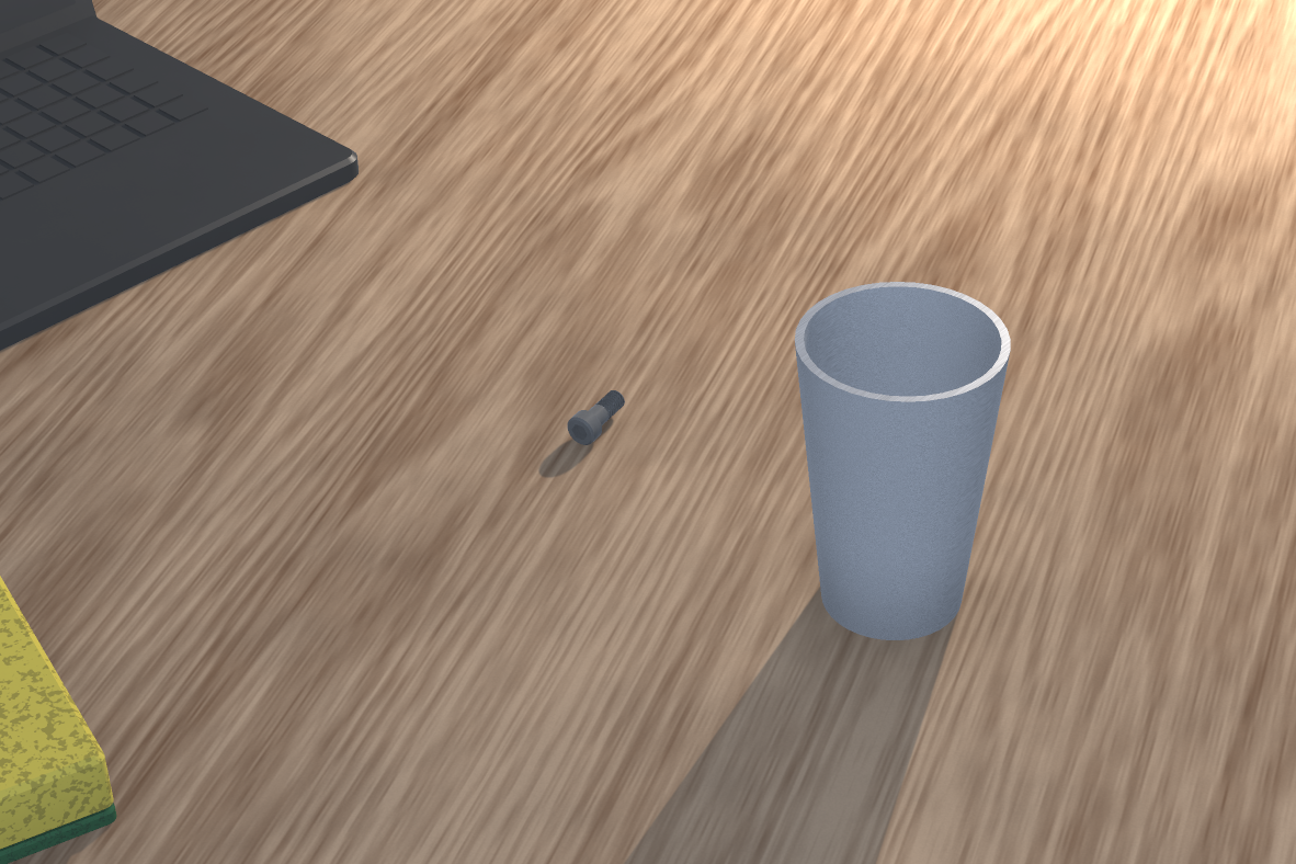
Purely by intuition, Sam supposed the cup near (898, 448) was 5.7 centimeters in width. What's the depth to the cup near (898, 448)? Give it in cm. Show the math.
Physical size ≈ 6.1 cm
Endpoints: (805, 442), (985, 477)
Size in pixels = √((985 - 805)² + (477 - 442)²) = 183 px
Focal length ≈ 2530 px
Distance = focal length · physical size / size in pixels = 2530 · 6.1 / 183 = 84.3 cm
